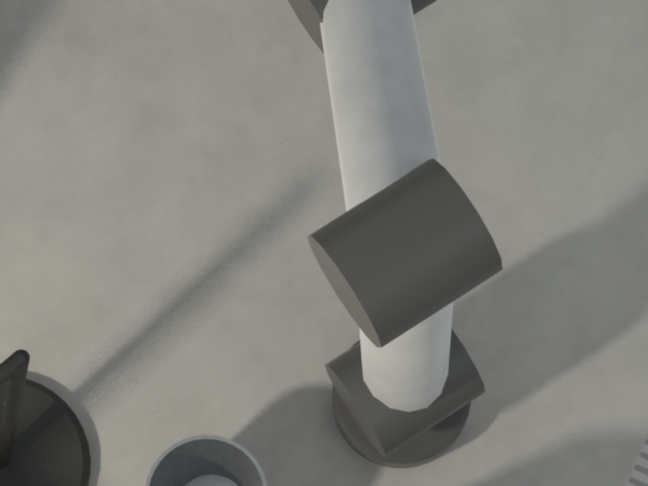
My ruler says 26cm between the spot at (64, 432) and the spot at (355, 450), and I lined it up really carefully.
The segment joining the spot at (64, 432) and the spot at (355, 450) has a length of 26cm.
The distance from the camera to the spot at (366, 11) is 193cm.
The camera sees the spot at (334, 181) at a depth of 235cm.
